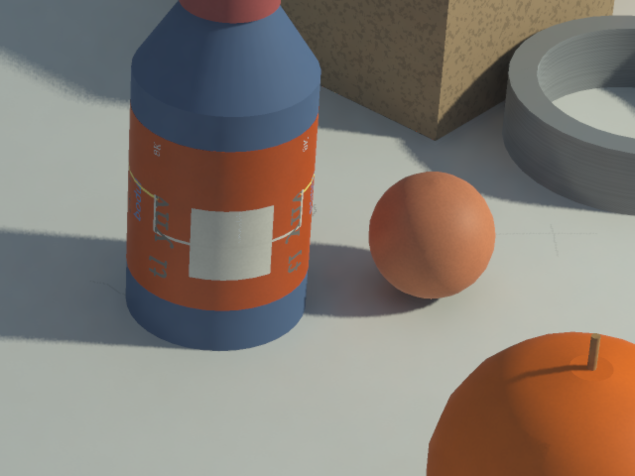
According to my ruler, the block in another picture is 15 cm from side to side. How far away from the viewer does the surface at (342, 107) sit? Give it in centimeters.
It's roughly 97 cm from the lens.
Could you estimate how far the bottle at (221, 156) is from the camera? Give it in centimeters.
Somewhere near 80.7 cm.
